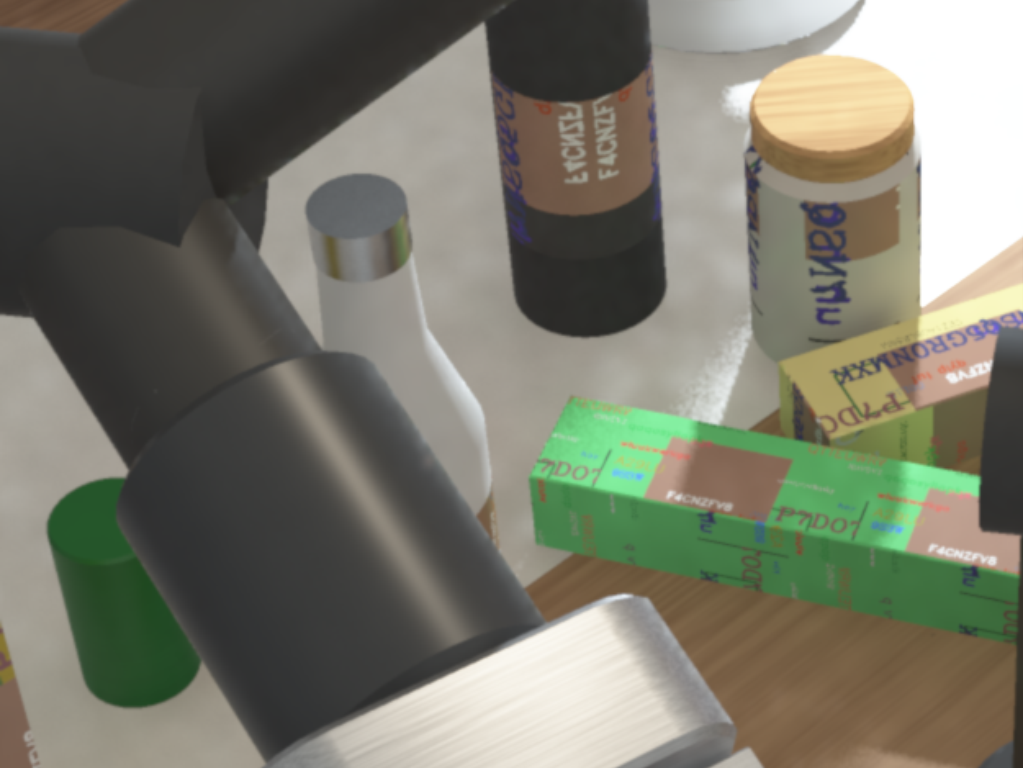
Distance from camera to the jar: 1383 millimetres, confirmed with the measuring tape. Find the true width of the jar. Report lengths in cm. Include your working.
Depth: about 138.3 cm (your figure)
Opposite edges: (746, 211), (919, 204)
Apparent span = sqrt((919 - 746)^2 + (211 - 204)^2) = 173 px
Focal length: about 3390 px
Physical span = depth * apparent span / focal length = 138.3 * 173 / 3390 = 7.1 cm
